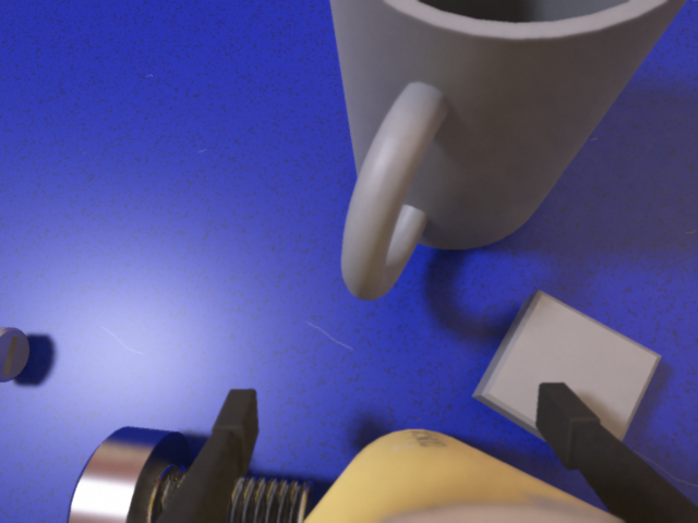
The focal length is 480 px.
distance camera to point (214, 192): 18.9 centimeters.
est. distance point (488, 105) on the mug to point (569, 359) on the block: 8.5 centimeters.
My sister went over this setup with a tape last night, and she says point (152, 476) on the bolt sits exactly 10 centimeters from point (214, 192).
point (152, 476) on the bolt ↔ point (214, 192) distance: 10 centimeters.
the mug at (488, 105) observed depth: 8.8 centimeters.
